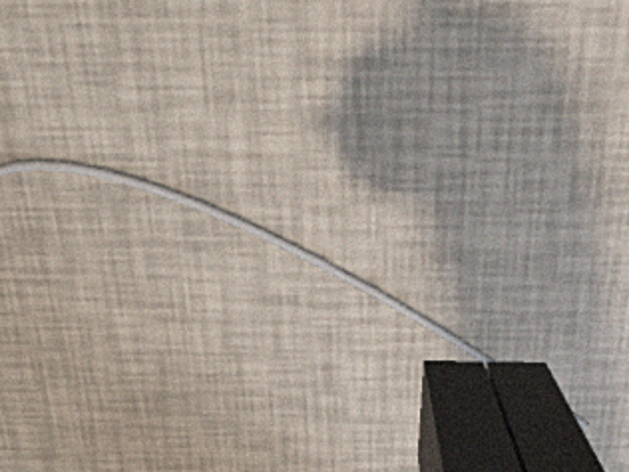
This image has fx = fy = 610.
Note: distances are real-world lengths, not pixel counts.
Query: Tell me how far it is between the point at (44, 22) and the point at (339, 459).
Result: About 24.9 centimeters.
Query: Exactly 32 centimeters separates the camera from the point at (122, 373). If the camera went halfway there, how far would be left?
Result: It works out to 16 centimeters.
